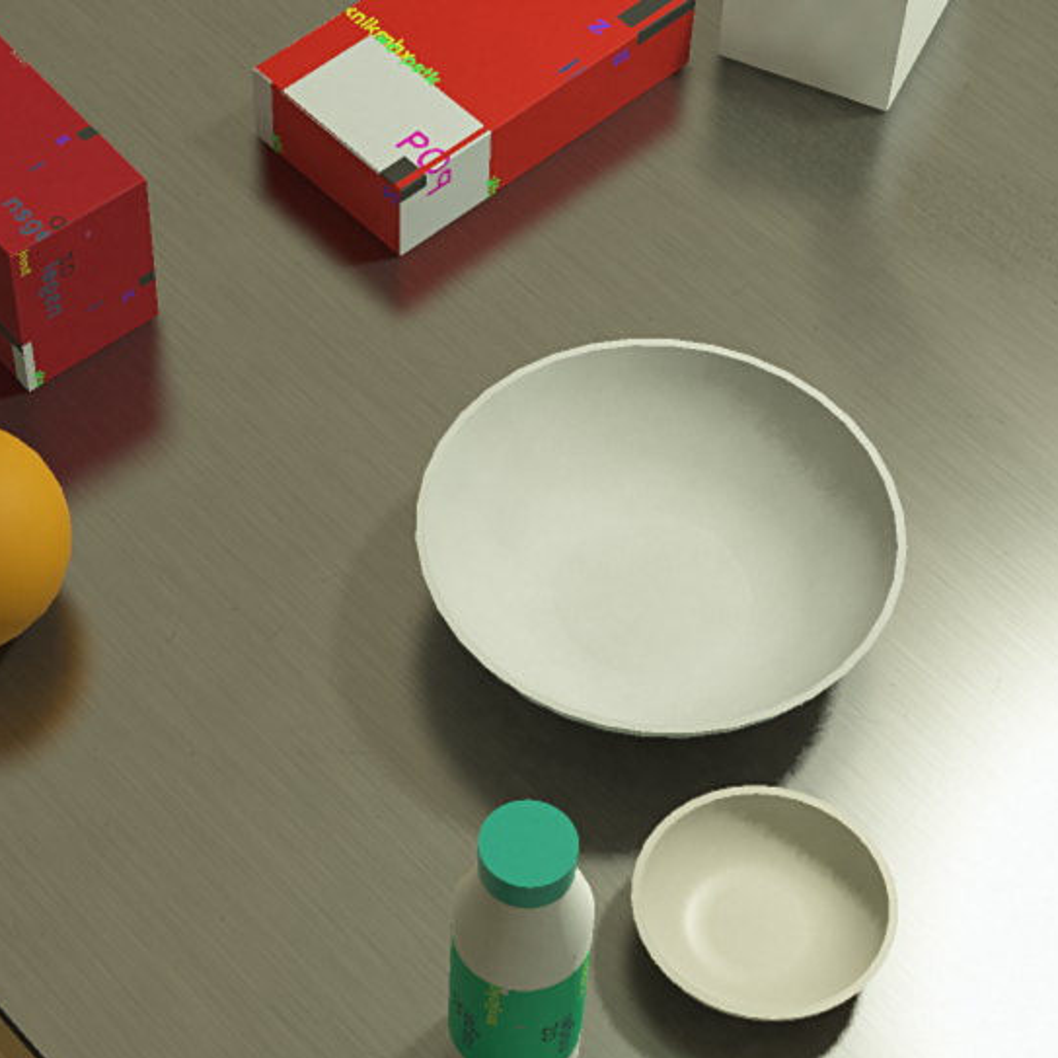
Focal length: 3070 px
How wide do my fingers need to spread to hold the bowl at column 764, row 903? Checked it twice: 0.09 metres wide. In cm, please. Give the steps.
Real size ≈ 9.0 cm (from the question)
So the width is 9.0 cm.
